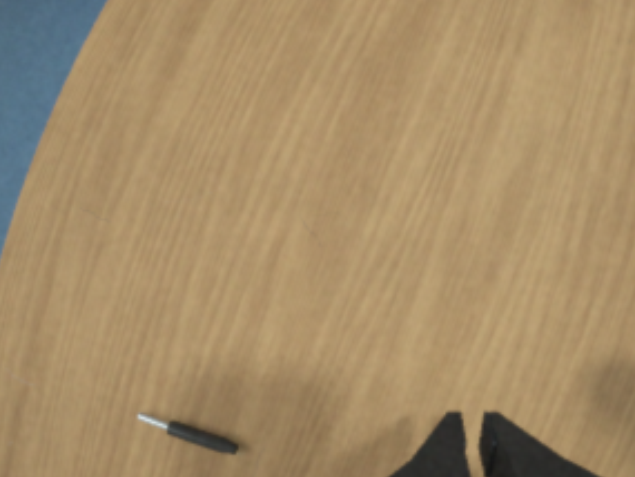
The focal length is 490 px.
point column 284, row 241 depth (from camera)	21cm
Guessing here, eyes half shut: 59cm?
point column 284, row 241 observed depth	21cm
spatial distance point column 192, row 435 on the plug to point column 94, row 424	6cm
